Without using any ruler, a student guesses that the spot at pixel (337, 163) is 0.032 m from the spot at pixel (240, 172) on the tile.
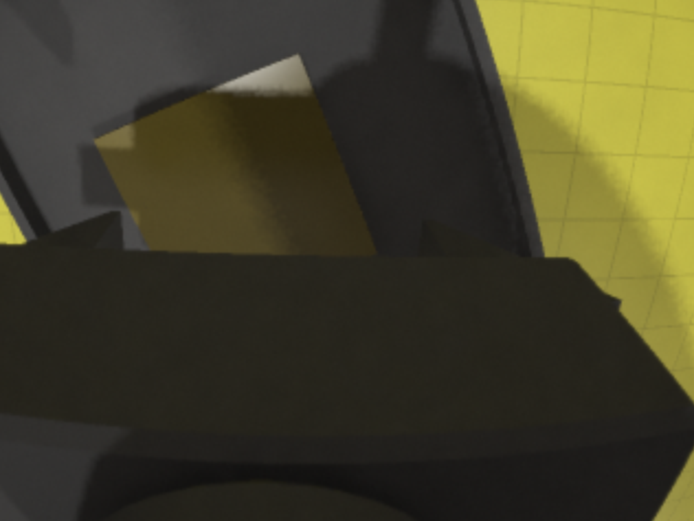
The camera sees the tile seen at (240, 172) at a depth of 0.17 m.
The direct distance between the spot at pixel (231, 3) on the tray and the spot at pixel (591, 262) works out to 0.144 m.
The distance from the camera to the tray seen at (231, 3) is 0.15 m.
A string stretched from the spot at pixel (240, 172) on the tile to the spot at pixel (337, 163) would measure 0.028 m.
